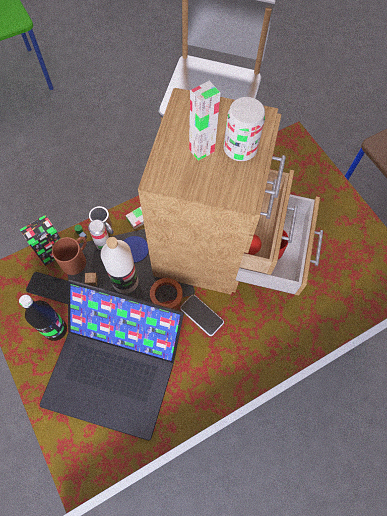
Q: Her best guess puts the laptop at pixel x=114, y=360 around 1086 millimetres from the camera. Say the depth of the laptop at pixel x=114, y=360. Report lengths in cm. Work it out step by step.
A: Physical size ≈ 35.2 cm
Opposite edges: (62, 347), (169, 377)
Apparent size = √((169 - 62)² + (377 - 347)²) = 111 px
Focal length ≈ 440 px
Depth = focal length · physical size / apparent size = 440 · 35.2 / 111 = 139.5 cm
